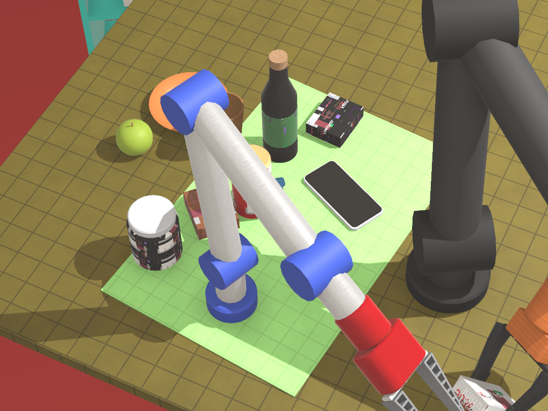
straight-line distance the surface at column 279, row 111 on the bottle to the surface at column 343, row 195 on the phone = 0.18 m
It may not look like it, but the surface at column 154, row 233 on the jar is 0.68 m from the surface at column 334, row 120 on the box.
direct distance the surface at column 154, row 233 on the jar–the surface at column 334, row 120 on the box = 0.68 m
